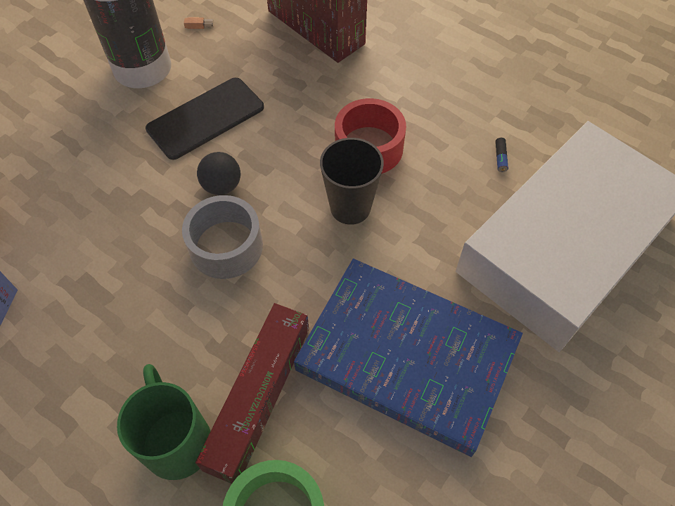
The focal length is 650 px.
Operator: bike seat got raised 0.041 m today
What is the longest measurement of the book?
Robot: Estimated 0.216 m.
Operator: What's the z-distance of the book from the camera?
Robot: That's 0.733 m.
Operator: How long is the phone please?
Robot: It's about 0.16 m long.
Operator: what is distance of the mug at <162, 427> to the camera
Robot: About 0.717 m from the camera.
